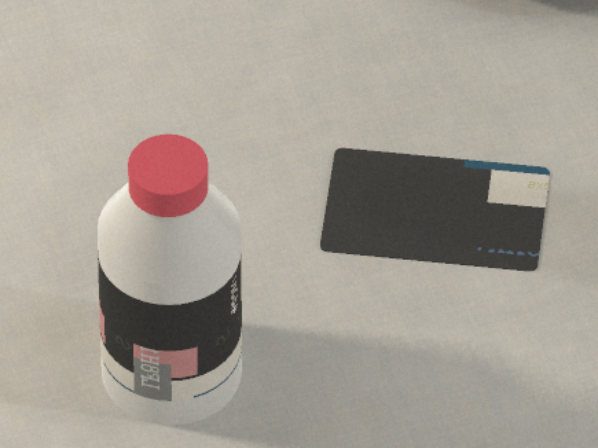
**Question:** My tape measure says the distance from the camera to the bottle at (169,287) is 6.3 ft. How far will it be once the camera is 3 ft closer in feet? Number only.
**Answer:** 3.3

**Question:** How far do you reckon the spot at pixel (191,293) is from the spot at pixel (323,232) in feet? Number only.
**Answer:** 0.3

